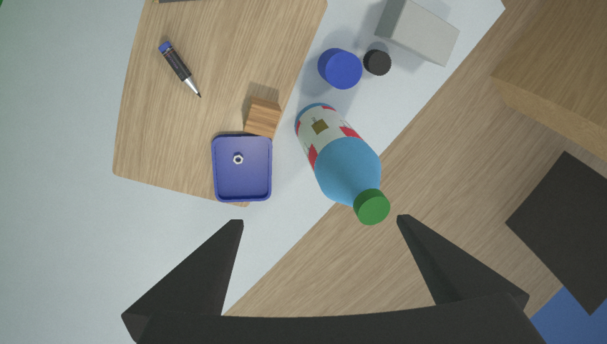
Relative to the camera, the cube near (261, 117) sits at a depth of 36.8 centimetres.
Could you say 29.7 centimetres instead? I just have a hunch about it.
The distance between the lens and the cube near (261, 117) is 36.8 centimetres.
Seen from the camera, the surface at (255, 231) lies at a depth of 50 centimetres.
